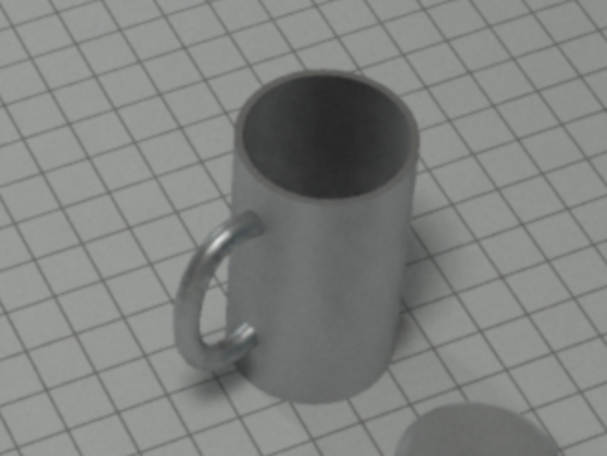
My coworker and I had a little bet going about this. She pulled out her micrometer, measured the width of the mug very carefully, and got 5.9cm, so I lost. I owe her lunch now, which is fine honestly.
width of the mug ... 5.9cm
